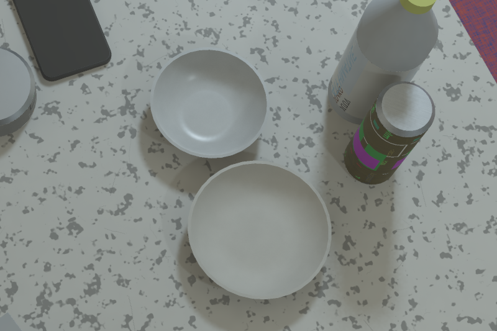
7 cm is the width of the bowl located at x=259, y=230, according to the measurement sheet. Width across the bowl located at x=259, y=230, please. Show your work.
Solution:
Actual size ~ 7.0 cm (from the question)
No estimate is needed, so the answer is 7.0 cm.
